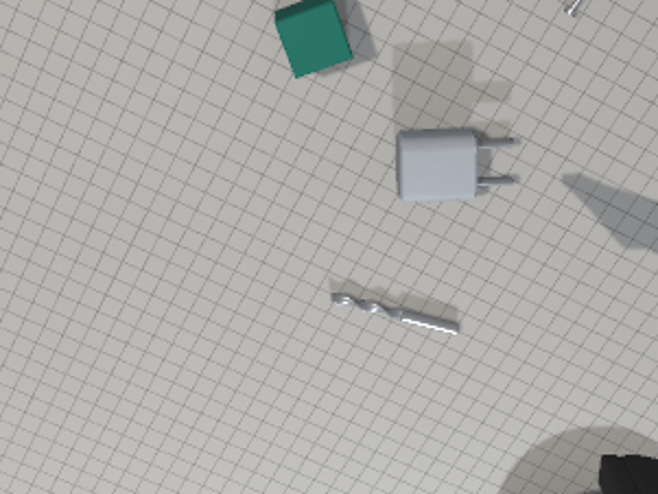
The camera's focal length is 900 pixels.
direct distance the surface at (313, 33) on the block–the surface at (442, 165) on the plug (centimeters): 8.7
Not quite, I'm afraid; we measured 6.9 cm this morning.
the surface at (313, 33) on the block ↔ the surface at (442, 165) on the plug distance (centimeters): 6.9
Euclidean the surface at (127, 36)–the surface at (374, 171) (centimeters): 10.6
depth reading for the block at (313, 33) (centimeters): 30.1
